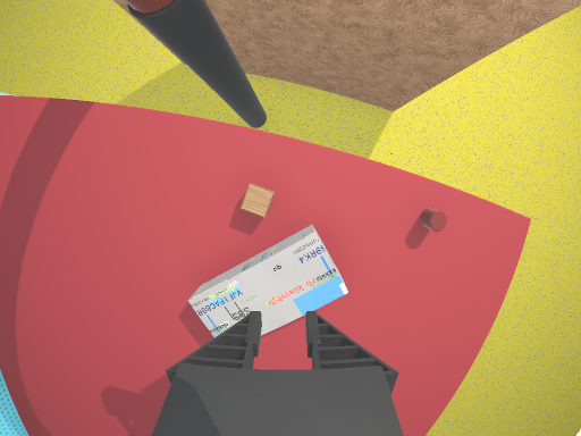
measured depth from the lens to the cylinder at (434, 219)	278 mm
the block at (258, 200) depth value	282 mm
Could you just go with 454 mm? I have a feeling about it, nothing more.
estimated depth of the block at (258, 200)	282 mm
